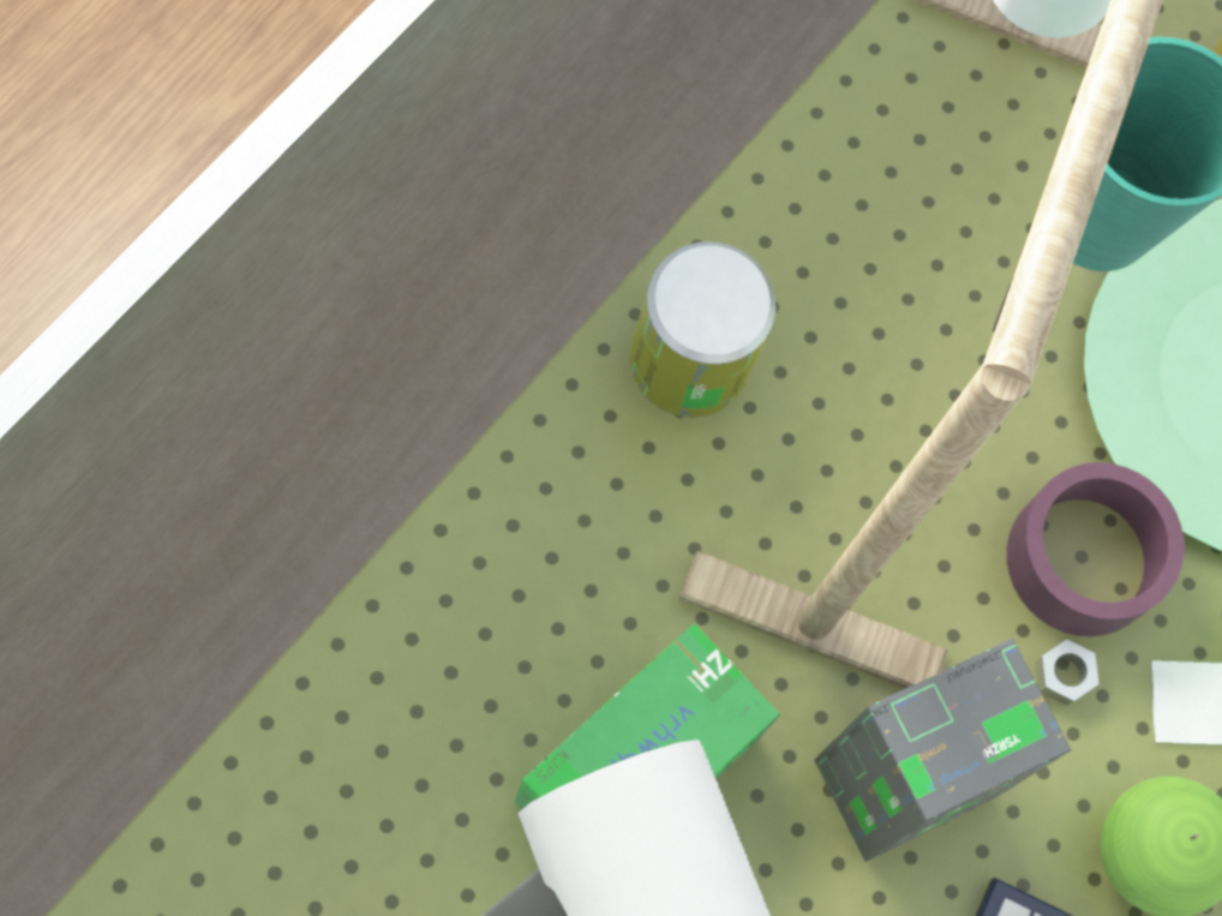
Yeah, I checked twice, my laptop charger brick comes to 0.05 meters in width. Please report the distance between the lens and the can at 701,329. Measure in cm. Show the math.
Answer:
Real size: about 7.0 cm
Endpoints: (644, 305), (757, 354)
Size in pixels = sqrt((757 - 644)^2 + (354 - 305)^2) = 123 px
Focal length: about 2430 px
Depth = focal length * real size / size in pixels = 2430 * 7.0 / 123 = 138.3 cm
